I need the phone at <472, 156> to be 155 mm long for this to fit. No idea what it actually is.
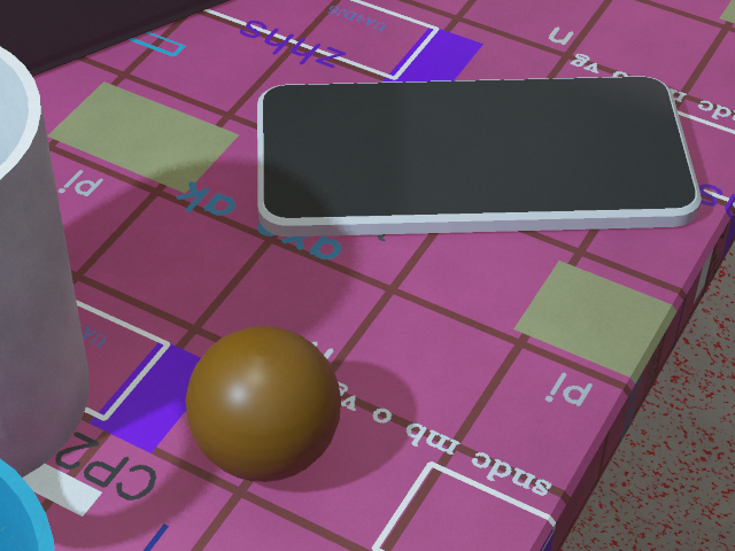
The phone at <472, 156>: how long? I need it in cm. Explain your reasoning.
Depth ≈ 52.4 cm
Edges: (257, 161), (688, 151)
Apparent size = √((688 - 257)² + (161 - 151)²) = 431 px
Focal length ≈ 1580 px
Physical size = depth · apparent size / focal length = 52.4 · 431 / 1580 = 14.3 cm
